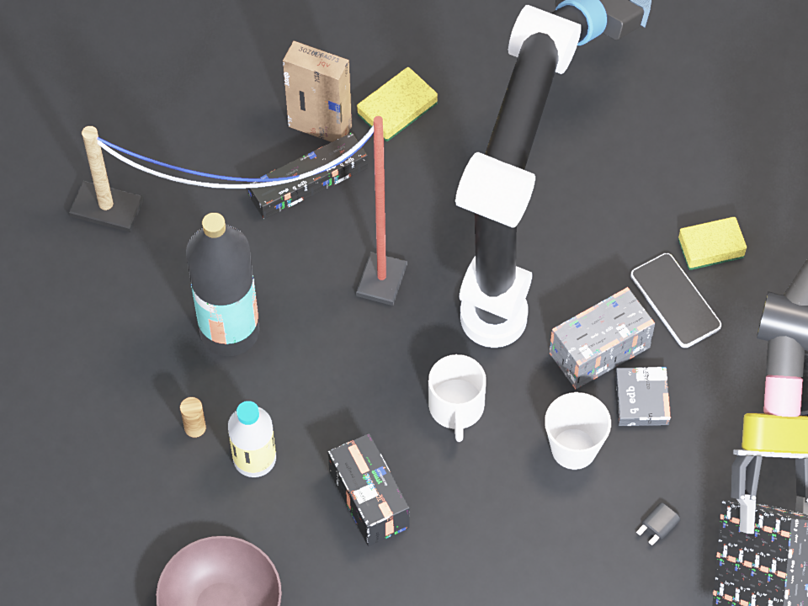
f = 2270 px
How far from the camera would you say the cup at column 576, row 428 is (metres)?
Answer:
The z-distance from the camera to the cup at column 576, row 428 is 3.25 m.
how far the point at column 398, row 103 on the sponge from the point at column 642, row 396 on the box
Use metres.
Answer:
The direct distance between the point at column 398, row 103 on the sponge and the point at column 642, row 396 on the box works out to 0.61 m.
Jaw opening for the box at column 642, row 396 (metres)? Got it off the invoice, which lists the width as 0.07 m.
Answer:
For the box at column 642, row 396, the width is 0.07 m.
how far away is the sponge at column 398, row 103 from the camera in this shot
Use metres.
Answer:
Seen from the camera, the sponge at column 398, row 103 lies at a depth of 3.38 m.
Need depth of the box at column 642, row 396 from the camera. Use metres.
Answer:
The box at column 642, row 396 sits 3.14 m from the camera.
